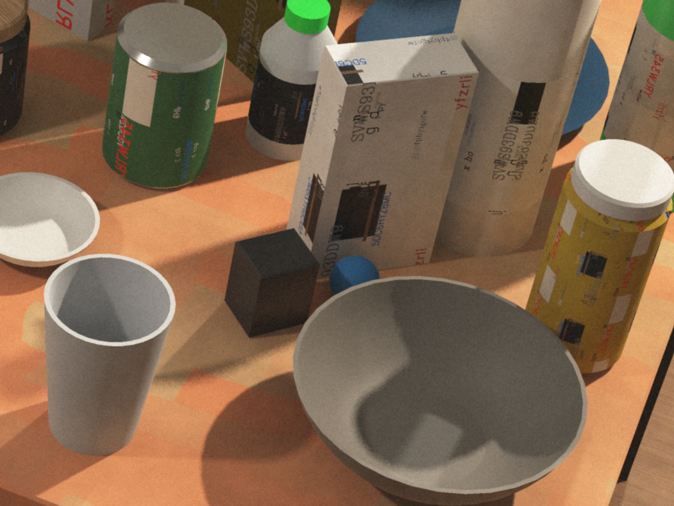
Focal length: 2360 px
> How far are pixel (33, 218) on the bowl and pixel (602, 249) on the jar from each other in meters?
Looks like 0.38 metres.
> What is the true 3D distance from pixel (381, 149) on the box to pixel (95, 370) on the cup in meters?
Estimated: 0.26 metres.
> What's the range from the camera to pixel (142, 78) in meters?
Roughly 1.56 metres.
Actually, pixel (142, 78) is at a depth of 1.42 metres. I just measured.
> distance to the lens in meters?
According to the information above, 1.42 metres.
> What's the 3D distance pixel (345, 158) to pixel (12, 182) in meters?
0.21 metres
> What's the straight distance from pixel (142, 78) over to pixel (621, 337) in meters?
0.33 metres
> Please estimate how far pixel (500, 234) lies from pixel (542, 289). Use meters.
0.09 metres
